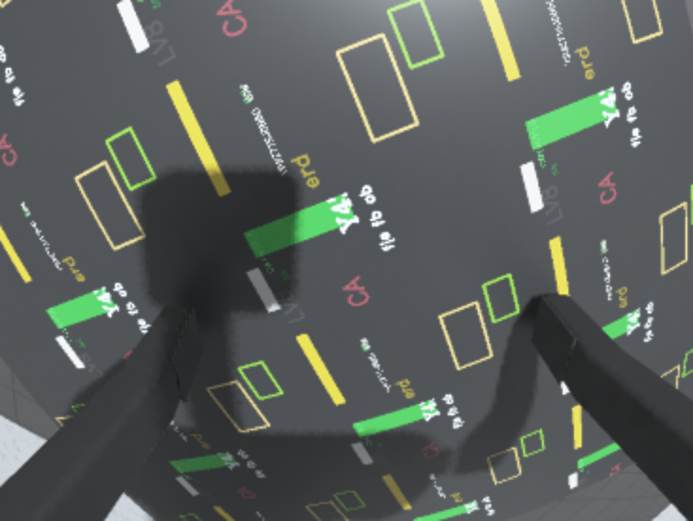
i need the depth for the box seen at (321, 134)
0.084 meters

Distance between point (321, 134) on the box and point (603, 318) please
0.089 meters

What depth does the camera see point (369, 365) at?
0.11 meters

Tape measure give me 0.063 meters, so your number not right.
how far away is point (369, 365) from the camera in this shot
0.063 meters

